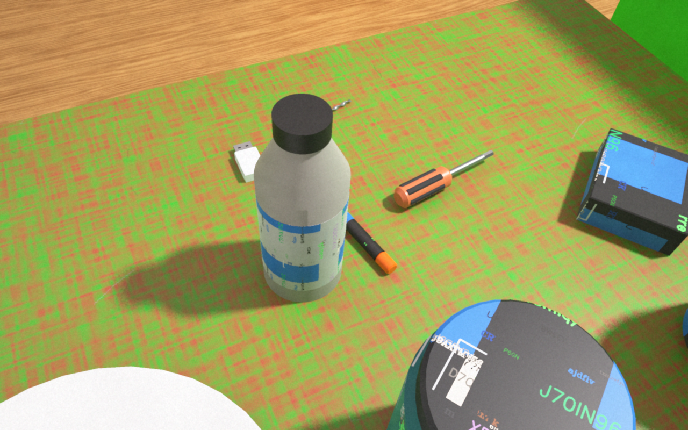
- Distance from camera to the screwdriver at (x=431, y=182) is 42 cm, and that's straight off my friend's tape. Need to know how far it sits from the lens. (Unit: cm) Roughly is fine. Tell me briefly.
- According to the information above, 42 cm.
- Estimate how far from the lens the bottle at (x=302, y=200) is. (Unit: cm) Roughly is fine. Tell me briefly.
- It's 29 cm away.
